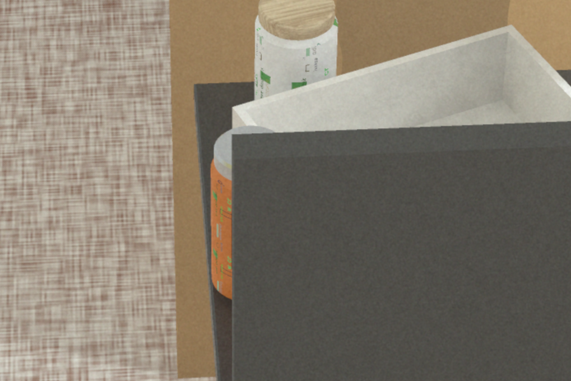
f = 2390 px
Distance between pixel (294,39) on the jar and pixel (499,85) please ~0.2 m
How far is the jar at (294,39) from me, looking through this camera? ~1.94 m
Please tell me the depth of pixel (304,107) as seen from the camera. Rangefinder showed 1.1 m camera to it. 1.1 m
